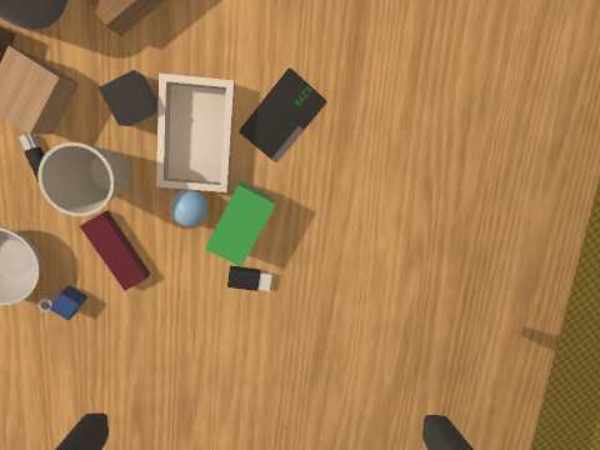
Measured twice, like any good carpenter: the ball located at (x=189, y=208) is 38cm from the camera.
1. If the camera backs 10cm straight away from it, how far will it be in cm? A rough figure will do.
48
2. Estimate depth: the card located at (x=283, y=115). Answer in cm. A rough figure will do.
41
